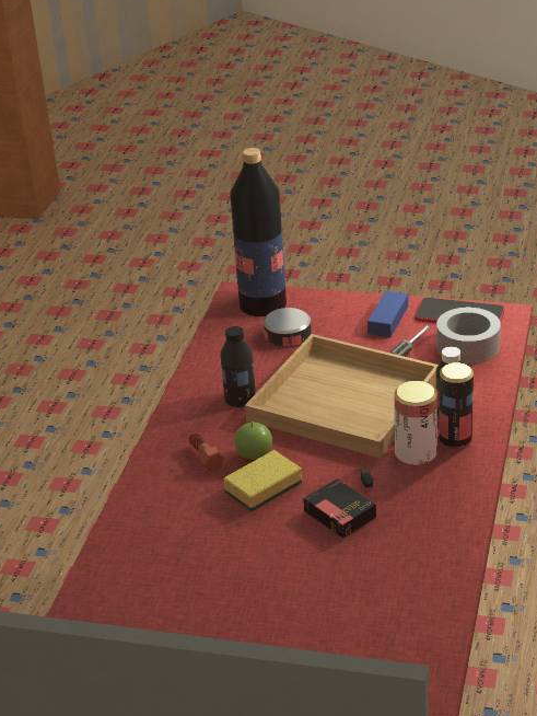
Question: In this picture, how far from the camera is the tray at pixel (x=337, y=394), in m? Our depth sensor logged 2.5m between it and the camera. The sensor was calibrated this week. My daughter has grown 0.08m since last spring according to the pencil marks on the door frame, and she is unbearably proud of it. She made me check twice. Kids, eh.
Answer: 2.5

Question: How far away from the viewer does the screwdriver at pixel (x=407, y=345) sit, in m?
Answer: 2.58

